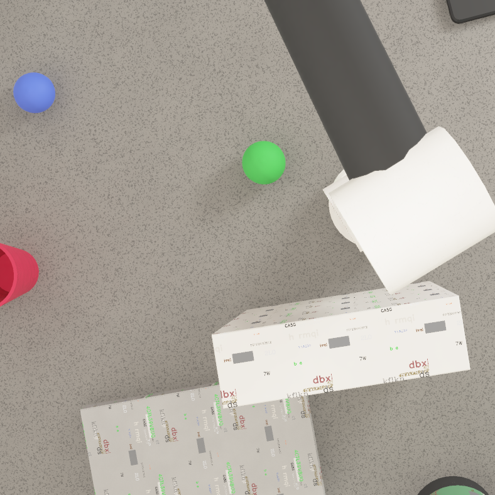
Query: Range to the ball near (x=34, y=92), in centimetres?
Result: 100 centimetres
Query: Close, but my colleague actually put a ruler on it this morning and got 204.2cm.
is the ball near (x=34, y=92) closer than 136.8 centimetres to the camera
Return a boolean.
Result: False
